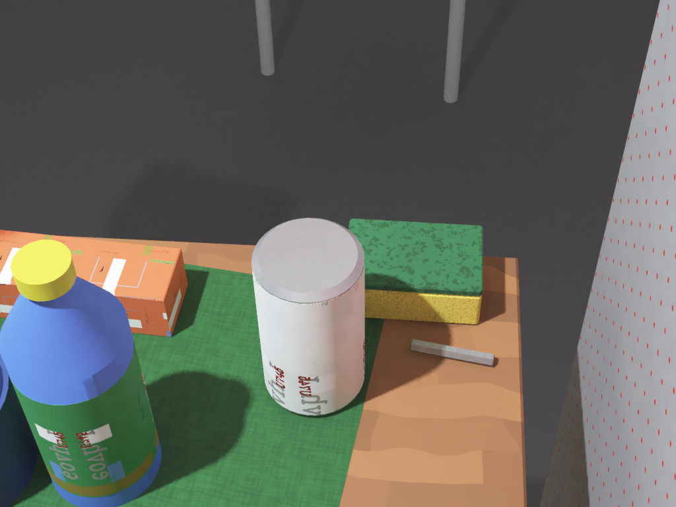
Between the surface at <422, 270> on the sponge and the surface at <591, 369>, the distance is 6.6 inches.
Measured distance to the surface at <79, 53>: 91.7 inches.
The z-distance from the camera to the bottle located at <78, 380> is 22.7 inches.
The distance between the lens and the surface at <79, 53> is 91.7 inches.
